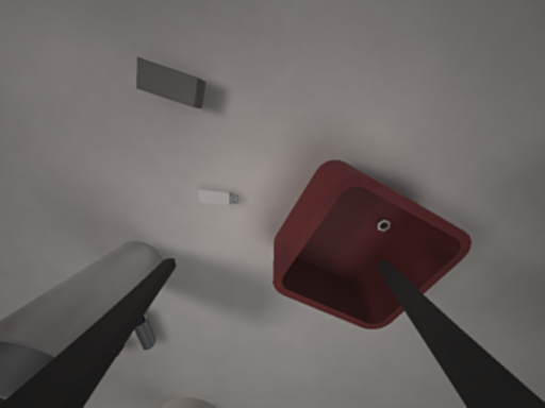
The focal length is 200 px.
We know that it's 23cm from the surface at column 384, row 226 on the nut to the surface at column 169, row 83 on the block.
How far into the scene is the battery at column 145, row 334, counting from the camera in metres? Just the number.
0.265
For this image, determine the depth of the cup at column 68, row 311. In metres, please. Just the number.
0.136
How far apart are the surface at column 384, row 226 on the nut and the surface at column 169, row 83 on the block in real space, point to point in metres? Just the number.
0.23
